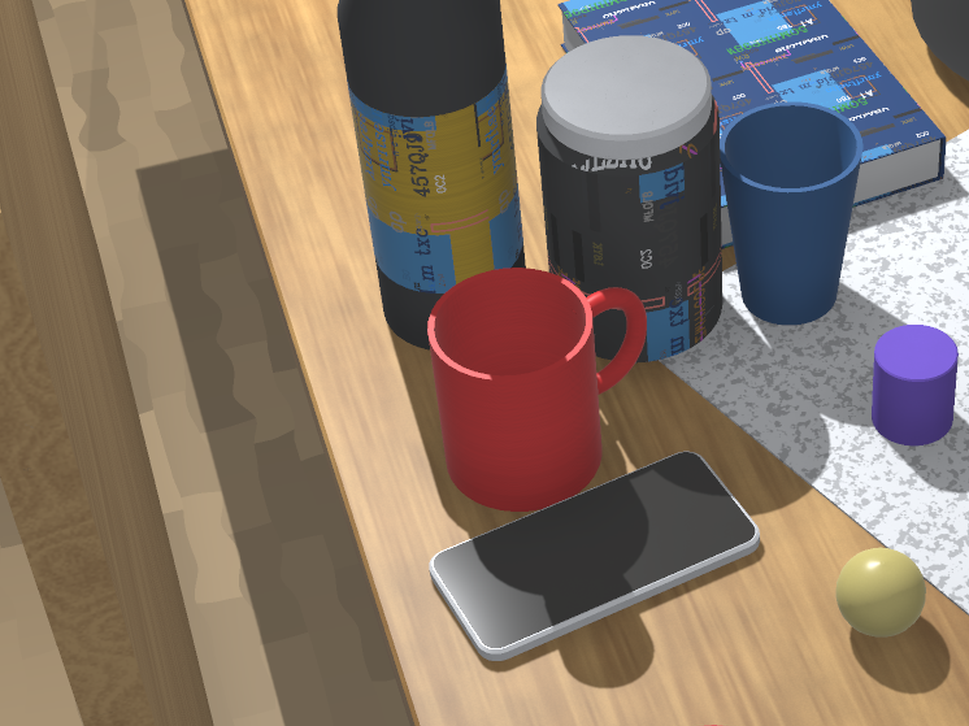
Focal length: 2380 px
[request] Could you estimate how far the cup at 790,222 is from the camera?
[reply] 1149 mm
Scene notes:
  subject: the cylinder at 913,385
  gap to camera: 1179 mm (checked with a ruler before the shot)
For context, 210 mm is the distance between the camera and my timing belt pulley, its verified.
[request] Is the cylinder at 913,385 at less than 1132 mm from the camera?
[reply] No
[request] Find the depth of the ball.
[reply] 1098 mm
